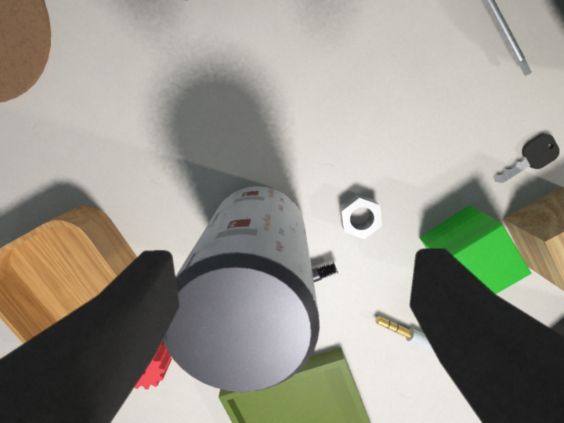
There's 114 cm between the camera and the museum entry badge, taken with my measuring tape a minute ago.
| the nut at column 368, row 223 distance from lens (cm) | 25 |
